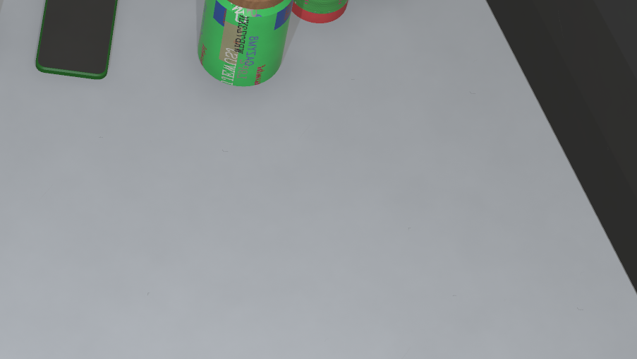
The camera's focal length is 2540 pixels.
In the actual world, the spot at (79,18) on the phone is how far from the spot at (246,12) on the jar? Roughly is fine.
About 0.2 meters
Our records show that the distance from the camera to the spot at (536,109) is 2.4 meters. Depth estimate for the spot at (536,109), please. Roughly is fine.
2.4 meters
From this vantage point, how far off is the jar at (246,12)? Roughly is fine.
About 2.3 meters
